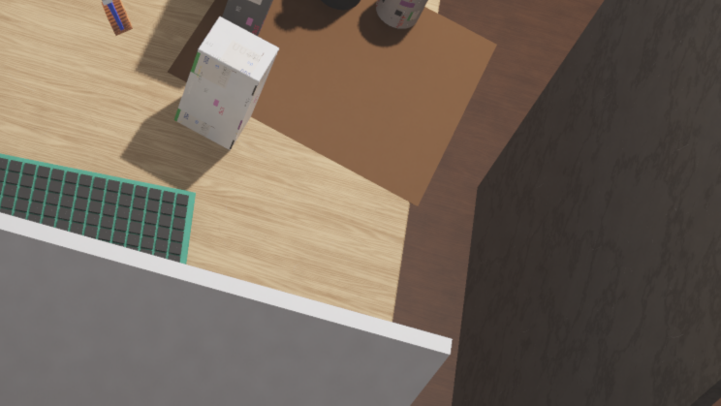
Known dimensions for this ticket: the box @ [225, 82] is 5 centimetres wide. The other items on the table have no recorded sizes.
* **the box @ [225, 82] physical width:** 5 centimetres
